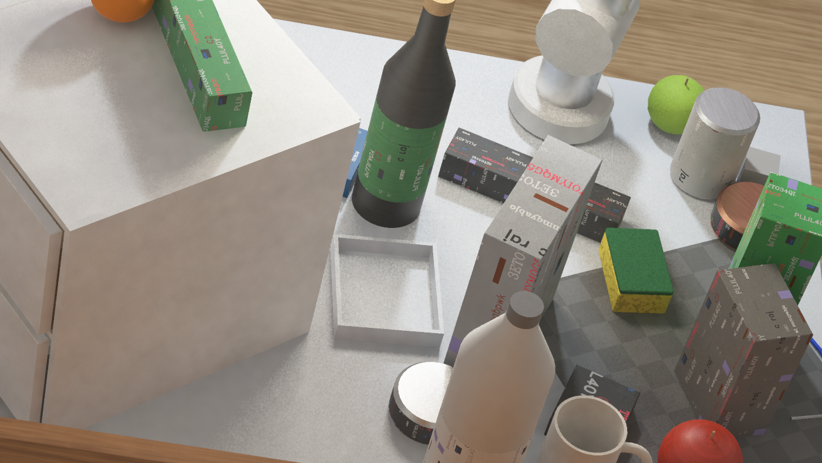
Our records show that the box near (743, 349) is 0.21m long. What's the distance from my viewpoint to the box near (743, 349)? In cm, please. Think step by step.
Actual span = 21.0 cm (as stated)
Edges: (707, 419), (780, 272)
Span in pixels = √((780 − 707)² + (419 − 272)²) = 164 px
Focal length ≈ 2300 px
Distance = focal length × actual span ÷ span in pixels = 2300 × 21.0 ÷ 164 = 294.5 cm
